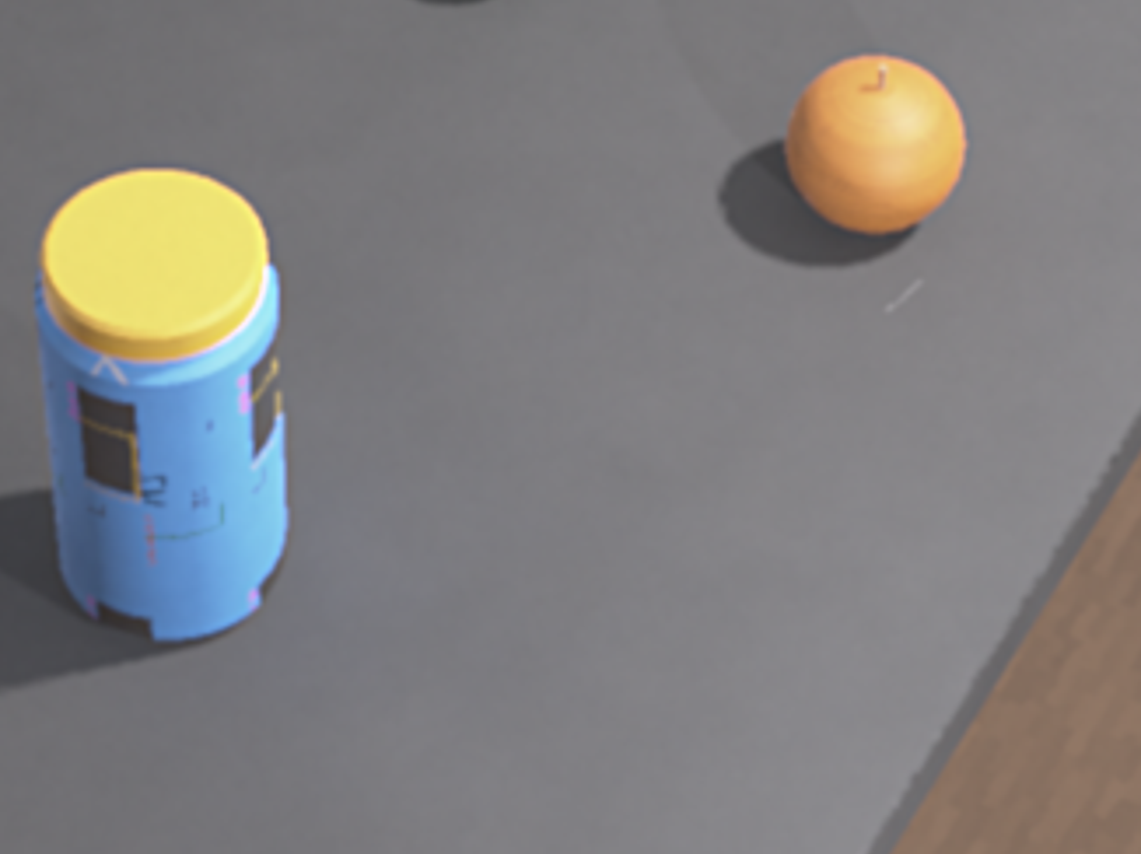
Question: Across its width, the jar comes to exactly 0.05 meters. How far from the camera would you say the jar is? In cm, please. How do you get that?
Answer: Real span = 5.0 cm, as given
Edge pixels: (48, 411), (279, 399)
Span in the image = sqrt((279 - 48)^2 + (411 - 399)^2) = 231 px
Focal length: about 4250 px
Distance from the camera = focal length * real span / span in the image = 4250 * 5.0 / 231 = 92.0 cm
